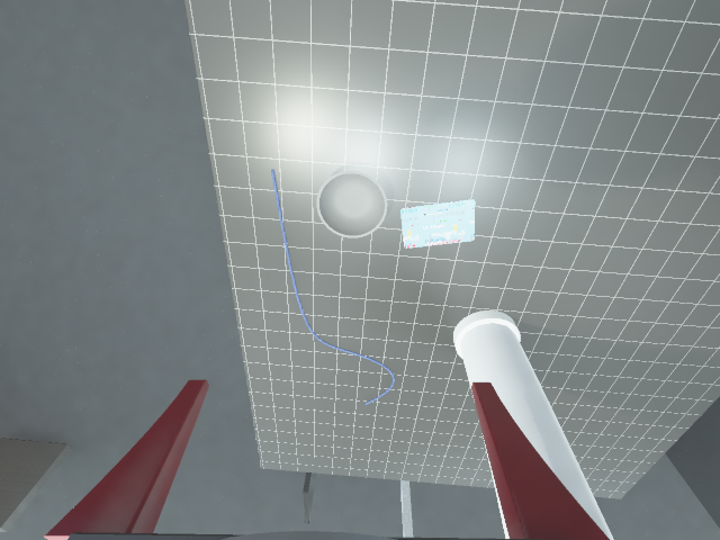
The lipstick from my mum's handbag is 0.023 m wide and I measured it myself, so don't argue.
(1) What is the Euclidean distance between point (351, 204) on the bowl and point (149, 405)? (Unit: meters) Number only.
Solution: 2.263
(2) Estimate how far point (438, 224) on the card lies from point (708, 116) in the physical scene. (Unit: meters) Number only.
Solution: 0.278
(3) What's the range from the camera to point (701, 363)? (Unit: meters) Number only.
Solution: 0.508
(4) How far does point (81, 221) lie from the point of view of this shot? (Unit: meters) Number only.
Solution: 1.409
